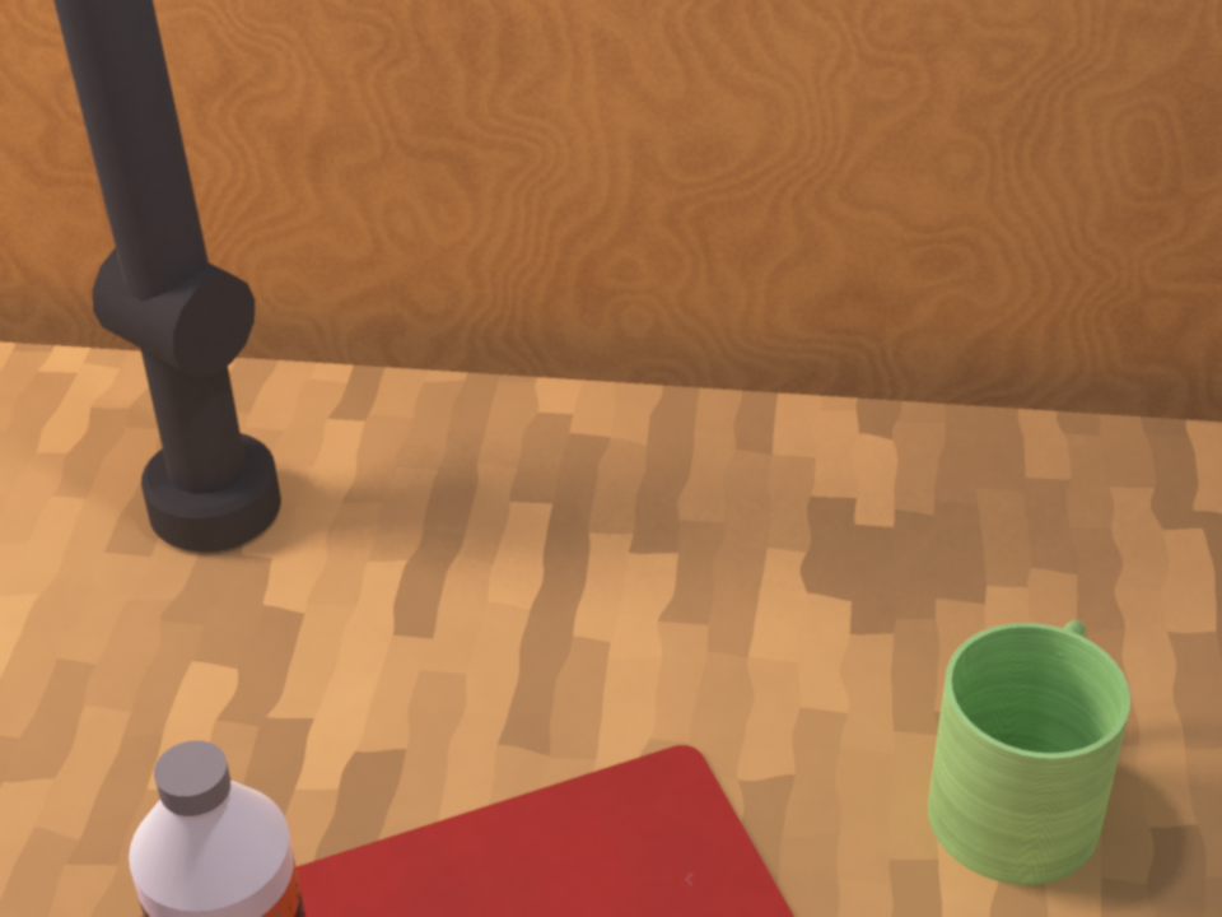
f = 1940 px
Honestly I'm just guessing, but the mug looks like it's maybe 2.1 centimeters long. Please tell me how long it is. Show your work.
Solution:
Distance from the camera ≈ 95.9 cm
Edges: (1010, 883), (1047, 626)
Apparent size = √((1047 - 1010)² + (883 - 626)²) = 260 px
Actual size = distance from the camera × apparent size / focal length = 95.9 × 260 / 1940 = 12.9 cm
